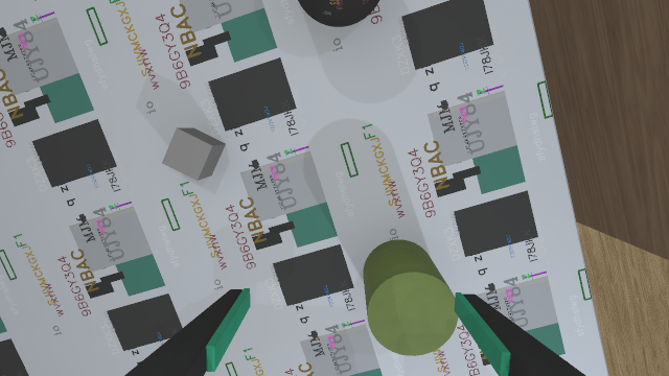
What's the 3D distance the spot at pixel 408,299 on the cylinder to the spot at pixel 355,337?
Roughly 10.1 cm.

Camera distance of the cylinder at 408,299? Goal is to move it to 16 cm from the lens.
I'd estimate 23 cm.

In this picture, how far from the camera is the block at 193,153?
The camera is 25.9 cm from the block at 193,153.

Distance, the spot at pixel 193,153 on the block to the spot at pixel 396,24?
About 17.5 cm apart.

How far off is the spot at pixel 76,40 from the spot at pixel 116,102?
My estimate is 5.4 cm.

